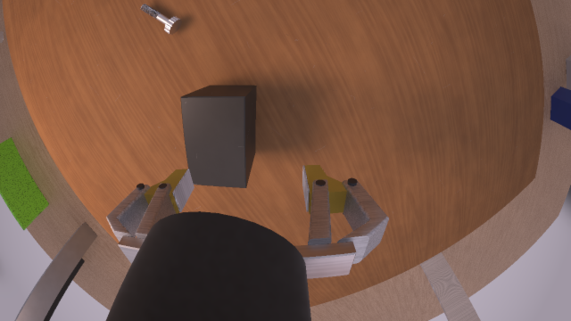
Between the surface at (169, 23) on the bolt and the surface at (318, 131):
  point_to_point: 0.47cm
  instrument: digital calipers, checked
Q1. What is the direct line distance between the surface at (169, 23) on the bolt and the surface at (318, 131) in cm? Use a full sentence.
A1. Roughly 19.6cm. The 0.47cm figure must have the wrong number or unit.

